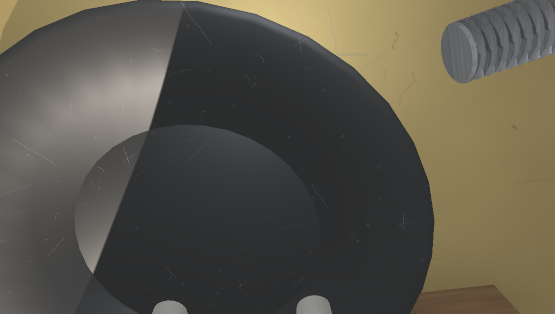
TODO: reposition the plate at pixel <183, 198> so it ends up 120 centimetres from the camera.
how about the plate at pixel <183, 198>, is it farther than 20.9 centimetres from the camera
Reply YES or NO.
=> NO
